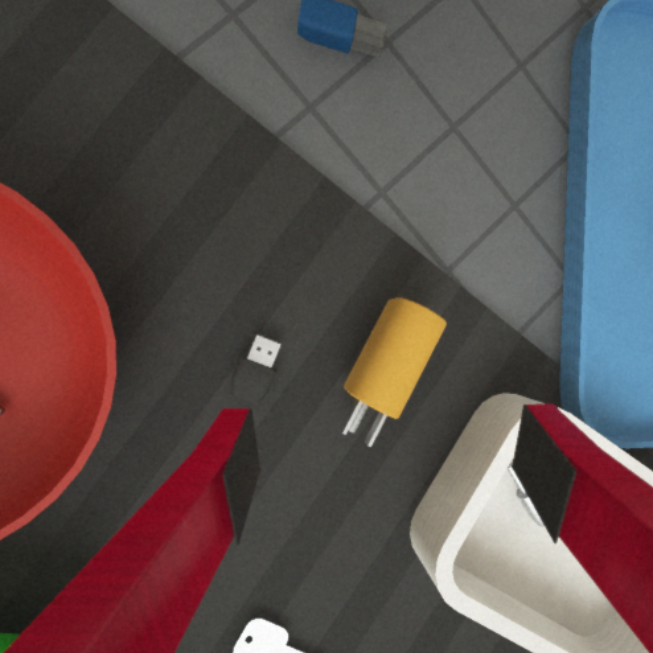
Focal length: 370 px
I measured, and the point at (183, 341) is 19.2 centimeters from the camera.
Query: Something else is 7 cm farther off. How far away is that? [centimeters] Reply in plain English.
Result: That would be 26.2 cm.
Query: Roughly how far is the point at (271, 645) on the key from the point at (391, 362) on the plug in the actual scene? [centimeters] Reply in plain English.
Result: 16.6 cm
